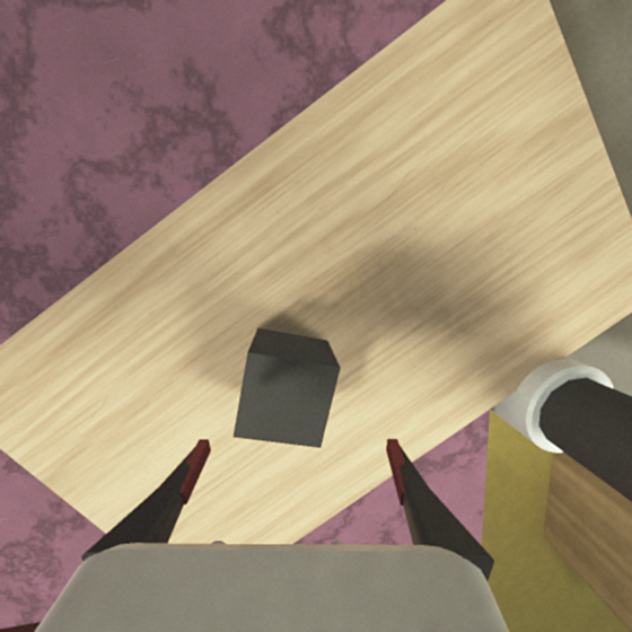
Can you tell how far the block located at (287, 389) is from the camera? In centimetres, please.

18.5 cm

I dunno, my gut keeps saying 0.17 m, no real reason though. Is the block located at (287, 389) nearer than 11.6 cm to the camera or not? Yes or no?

no

